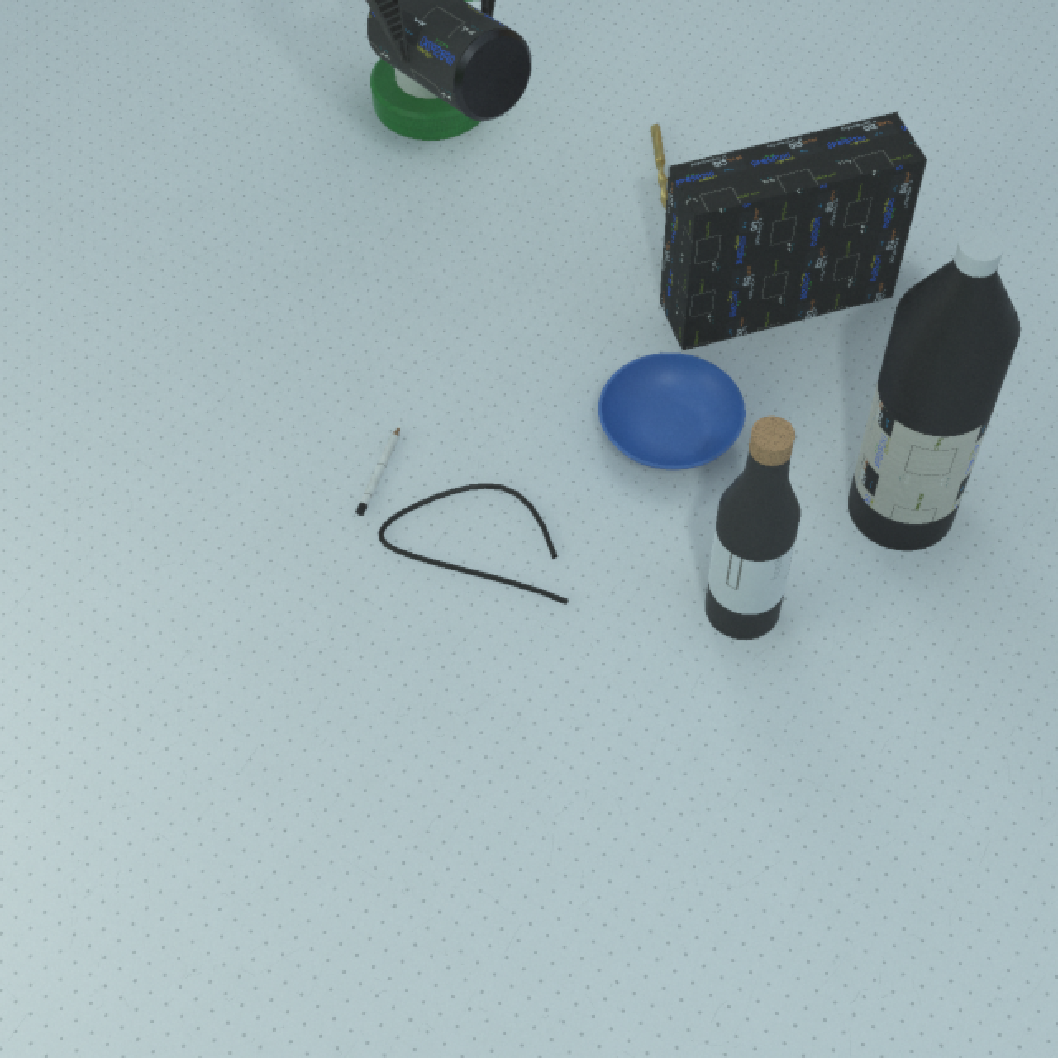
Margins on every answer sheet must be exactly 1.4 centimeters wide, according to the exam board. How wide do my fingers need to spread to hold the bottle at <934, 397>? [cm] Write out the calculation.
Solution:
Depth ≈ 116.0 cm
Edges: (881, 369), (991, 408)
Size in pixels = √((991 - 881)² + (408 - 369)²) = 117 px
Focal length ≈ 1590 px
True size = depth × size in pixels / focal length = 116.0 × 117 / 1590 = 8.5 cm
